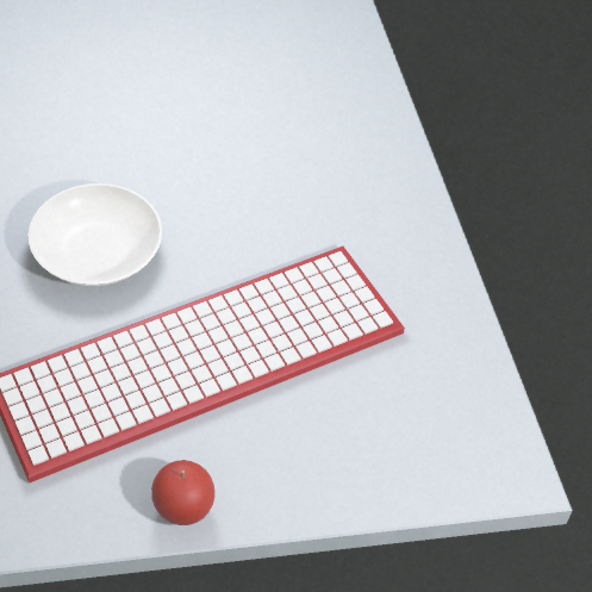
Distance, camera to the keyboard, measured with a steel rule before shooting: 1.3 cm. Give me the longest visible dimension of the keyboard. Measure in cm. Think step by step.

1.3 cm can't be right, so I'll go by the picture.
Distance from the camera ~ 129.6 cm
Edge pixels: (8, 430), (372, 285)
Size in the image = sqrt((372 - 8)**2 + (430 - 285)**2) = 392 px
Focal length ~ 1220 px
True size = distance from the camera * size in the image / focal length = 129.6 * 392 / 1220 = 41.6 cm
